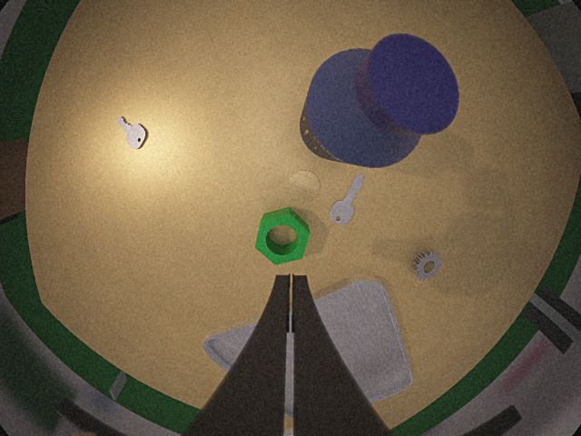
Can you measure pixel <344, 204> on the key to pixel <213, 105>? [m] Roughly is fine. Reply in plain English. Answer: 0.13 m or so.
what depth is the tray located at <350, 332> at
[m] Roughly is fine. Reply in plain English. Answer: Roughly 0.22 m from the viewpoint.
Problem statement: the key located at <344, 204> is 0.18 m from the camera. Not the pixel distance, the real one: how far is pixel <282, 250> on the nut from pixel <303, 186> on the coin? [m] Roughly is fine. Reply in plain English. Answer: It comes to 0.05 m.
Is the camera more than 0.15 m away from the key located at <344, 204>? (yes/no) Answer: Yes
